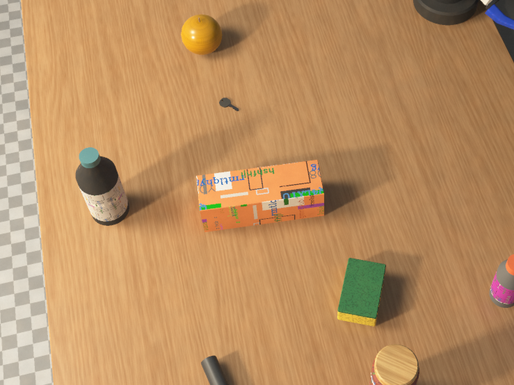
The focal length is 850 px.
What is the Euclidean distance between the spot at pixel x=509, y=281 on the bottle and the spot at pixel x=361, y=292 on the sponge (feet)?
0.7 feet
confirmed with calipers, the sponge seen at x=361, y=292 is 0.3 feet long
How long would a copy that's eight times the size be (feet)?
2.4 feet
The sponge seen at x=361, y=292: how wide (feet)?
0.2 feet
